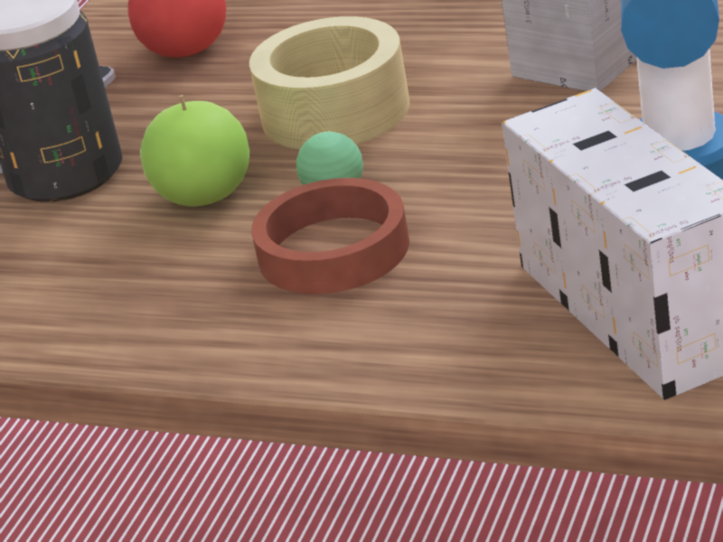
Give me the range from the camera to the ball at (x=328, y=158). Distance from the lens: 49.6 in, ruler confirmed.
49.6 in
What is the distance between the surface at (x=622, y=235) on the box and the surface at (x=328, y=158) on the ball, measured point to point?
around 11.5 in
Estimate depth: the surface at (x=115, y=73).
around 59.3 in
